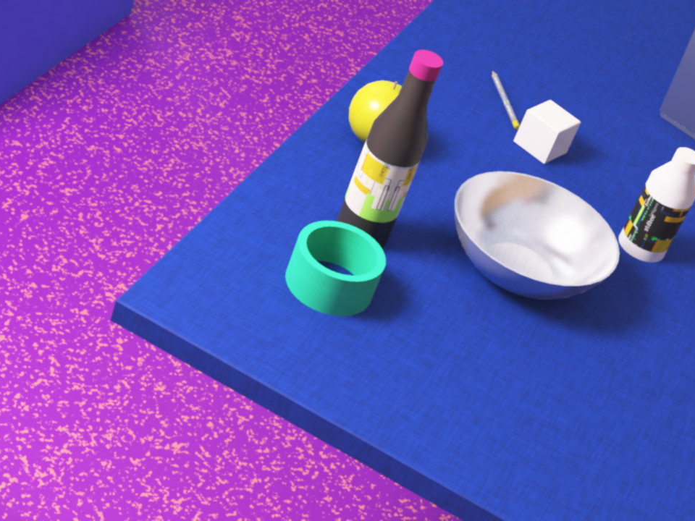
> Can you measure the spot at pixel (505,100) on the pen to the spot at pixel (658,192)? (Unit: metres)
About 0.3 m apart.
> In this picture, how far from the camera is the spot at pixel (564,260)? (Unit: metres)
1.85 m or so.
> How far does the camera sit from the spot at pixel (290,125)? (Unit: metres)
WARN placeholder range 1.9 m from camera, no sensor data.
Its depth is about 3.06 m.
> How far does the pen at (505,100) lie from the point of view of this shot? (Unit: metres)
Its depth is about 2.08 m.
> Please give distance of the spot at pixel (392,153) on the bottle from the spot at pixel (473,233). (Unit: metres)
I'd say 0.18 m.
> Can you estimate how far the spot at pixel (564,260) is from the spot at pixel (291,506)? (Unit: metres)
Straight line: 0.68 m.
